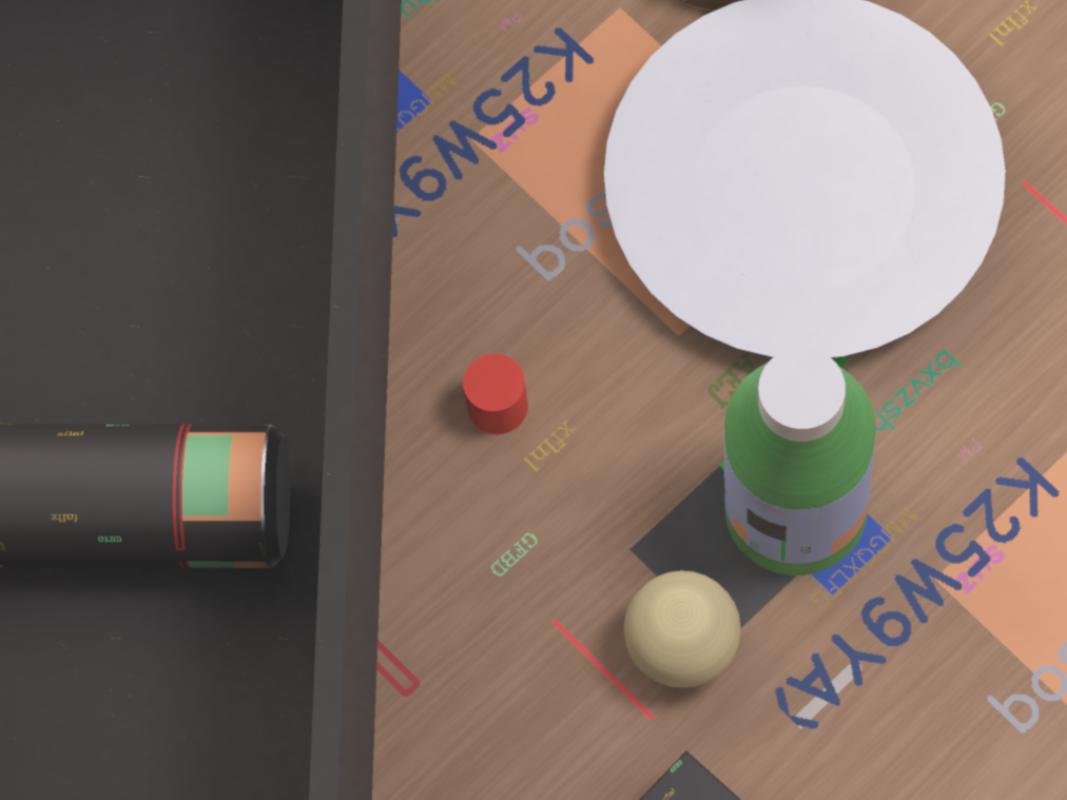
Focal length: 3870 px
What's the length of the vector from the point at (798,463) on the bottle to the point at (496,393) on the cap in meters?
0.15
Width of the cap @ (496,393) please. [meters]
0.02
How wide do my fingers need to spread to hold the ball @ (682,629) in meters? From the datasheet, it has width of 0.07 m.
0.07
